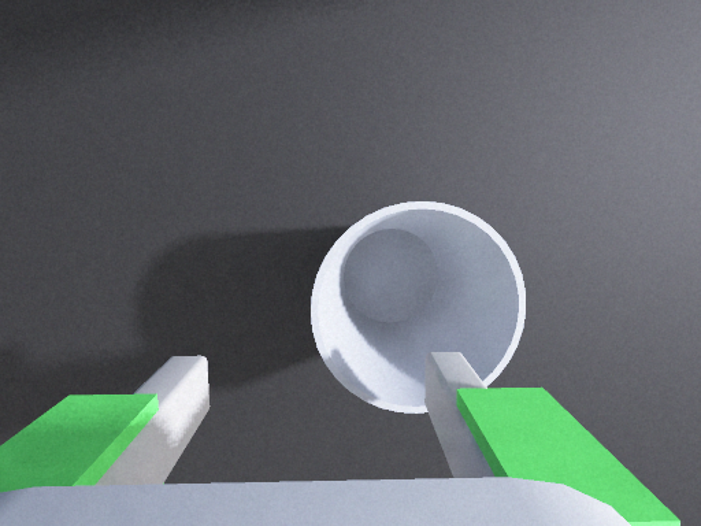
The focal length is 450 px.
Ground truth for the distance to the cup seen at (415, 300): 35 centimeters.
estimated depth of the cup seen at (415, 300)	35 centimeters.
